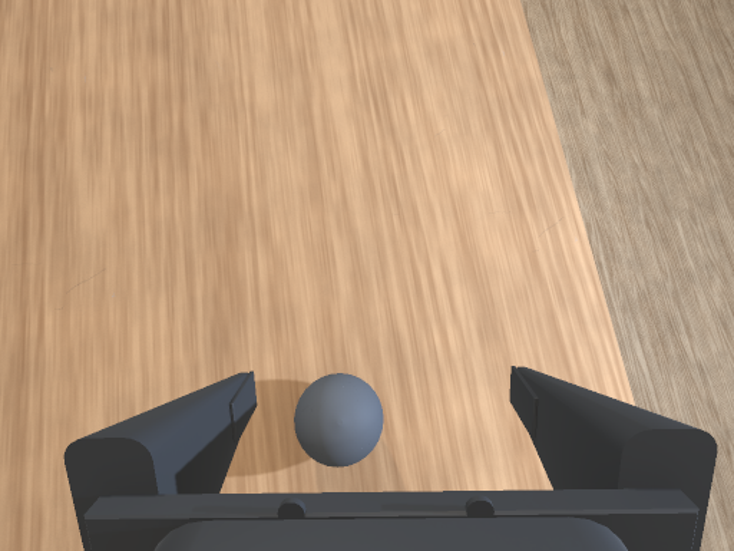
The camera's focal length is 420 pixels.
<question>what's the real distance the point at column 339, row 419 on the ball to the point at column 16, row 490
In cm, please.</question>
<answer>19.7 cm.</answer>
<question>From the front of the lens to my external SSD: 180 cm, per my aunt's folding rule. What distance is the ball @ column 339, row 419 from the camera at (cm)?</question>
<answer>22.2 cm.</answer>
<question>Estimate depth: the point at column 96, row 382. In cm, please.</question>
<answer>26.4 cm.</answer>
